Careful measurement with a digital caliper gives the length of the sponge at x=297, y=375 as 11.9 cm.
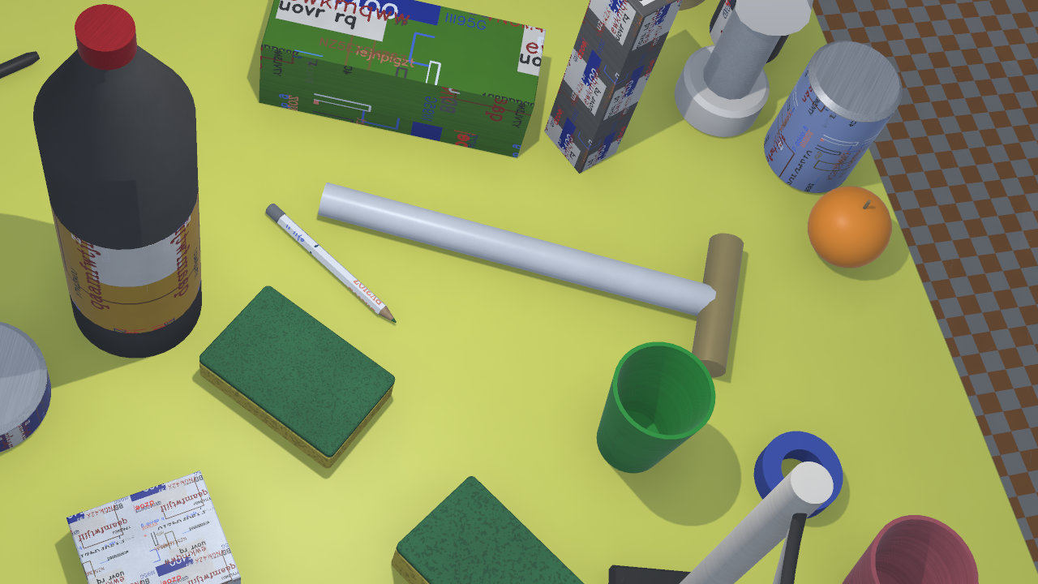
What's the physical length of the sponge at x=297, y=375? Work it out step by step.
Actual size ~ 11.9 cm (as stated)
Answer: 11.9 cm
